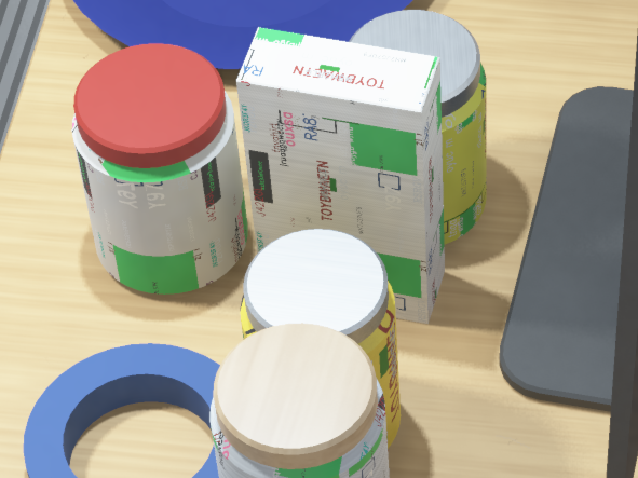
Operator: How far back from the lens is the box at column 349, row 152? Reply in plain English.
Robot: About 1.148 m.
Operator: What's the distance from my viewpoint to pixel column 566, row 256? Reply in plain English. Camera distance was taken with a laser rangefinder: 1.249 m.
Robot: Based on your figure, 1.249 m.
